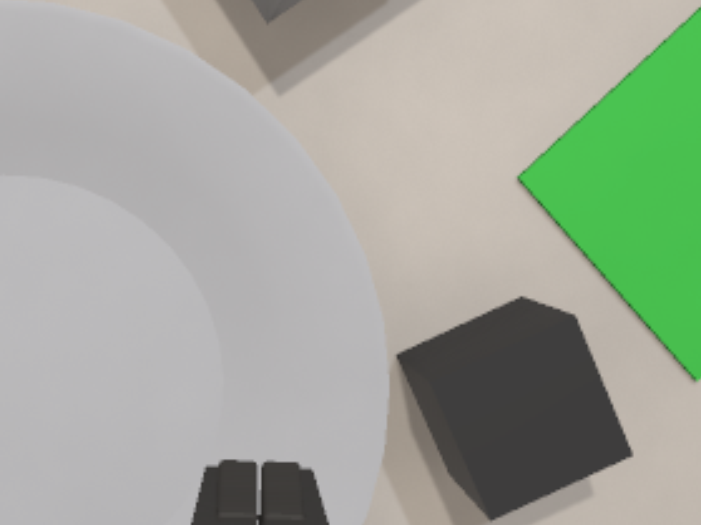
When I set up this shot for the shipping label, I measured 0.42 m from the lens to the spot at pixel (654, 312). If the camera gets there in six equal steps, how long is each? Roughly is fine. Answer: 0.07 m
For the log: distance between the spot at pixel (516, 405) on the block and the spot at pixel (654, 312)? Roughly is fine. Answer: 0.09 m
